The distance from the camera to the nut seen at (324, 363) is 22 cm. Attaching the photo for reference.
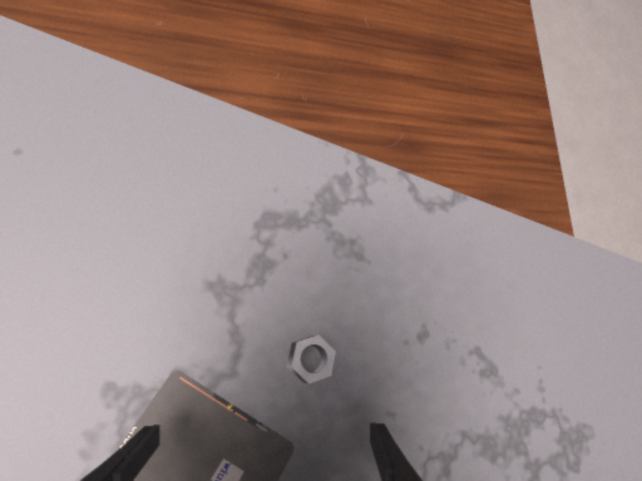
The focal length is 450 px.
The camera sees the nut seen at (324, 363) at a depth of 22 cm.
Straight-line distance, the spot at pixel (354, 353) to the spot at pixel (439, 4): 24.7 cm.
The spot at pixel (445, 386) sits 24.3 cm from the camera.
